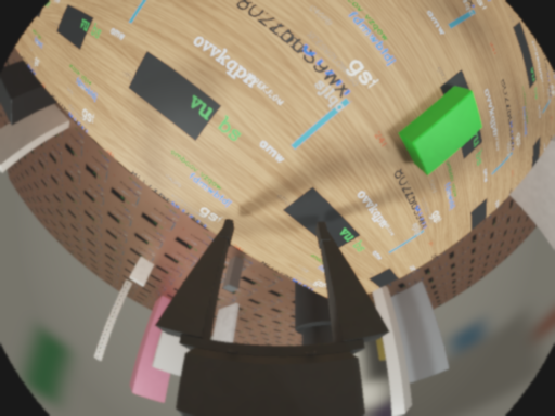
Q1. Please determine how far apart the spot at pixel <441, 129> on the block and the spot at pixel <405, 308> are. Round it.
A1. The 3D distance between the spot at pixel <441, 129> on the block and the spot at pixel <405, 308> comes to 256 cm.

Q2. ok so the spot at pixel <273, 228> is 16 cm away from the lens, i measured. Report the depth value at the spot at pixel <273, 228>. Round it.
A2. The distance from the camera to the spot at pixel <273, 228> is 16 cm.

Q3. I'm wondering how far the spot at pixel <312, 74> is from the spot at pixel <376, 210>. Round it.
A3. The distance from the spot at pixel <376, 210> to the spot at pixel <312, 74> is 11 cm.

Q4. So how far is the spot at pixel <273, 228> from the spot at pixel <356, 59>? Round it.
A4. Measured in 3D, the distance from the spot at pixel <273, 228> to the spot at pixel <356, 59> is 14 cm.

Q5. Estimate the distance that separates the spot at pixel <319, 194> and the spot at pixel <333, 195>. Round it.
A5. The distance from the spot at pixel <319, 194> to the spot at pixel <333, 195> is 1 cm.

